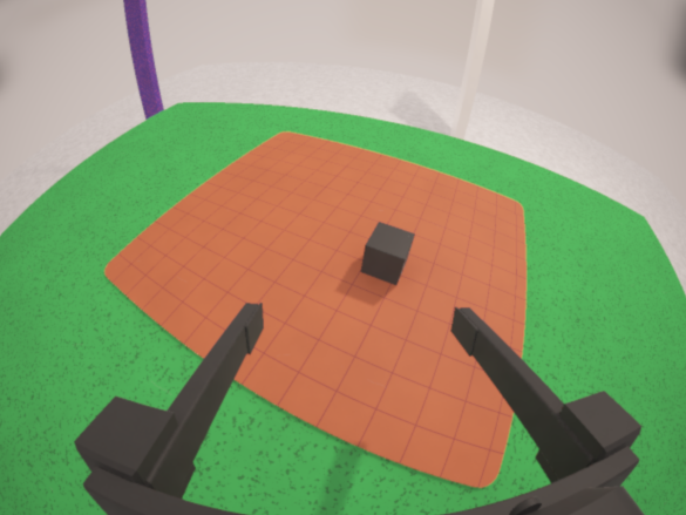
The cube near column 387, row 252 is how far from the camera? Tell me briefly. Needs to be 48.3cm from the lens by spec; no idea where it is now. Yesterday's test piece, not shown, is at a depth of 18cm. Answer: Depth: 19.1cm.
